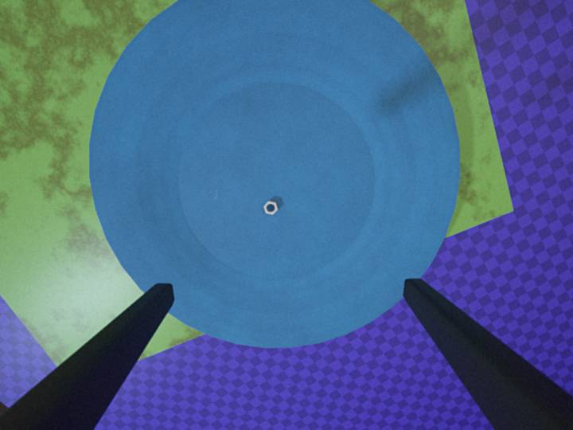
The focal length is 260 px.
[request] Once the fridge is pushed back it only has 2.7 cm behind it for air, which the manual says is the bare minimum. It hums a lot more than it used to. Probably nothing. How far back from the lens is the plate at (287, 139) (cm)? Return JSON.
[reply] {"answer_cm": 19.5}
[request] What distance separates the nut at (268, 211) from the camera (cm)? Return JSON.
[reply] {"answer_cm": 20.3}
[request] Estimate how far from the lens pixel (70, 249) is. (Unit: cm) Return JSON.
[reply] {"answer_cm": 21.7}
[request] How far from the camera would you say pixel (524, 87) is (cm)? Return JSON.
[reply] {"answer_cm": 19.2}
